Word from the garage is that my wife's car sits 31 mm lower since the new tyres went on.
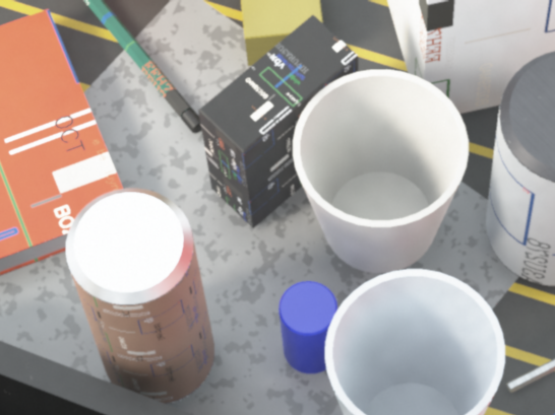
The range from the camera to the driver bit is 975 mm.
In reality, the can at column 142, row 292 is 51 mm wide.
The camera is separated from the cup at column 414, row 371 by 962 mm.
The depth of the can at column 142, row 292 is 850 mm.
